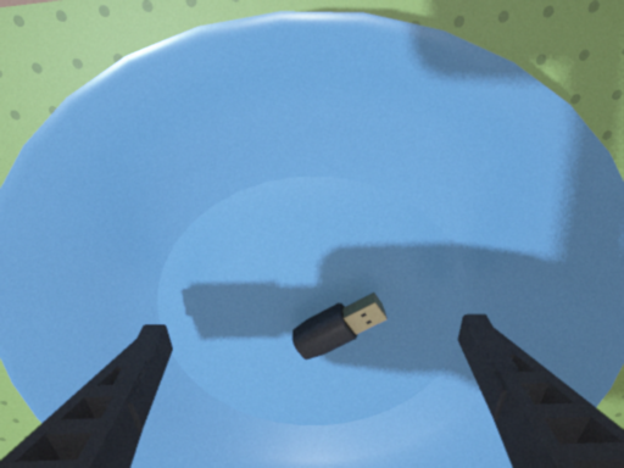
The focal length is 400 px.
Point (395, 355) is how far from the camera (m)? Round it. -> About 0.15 m
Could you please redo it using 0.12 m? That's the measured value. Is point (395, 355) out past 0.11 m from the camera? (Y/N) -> Y
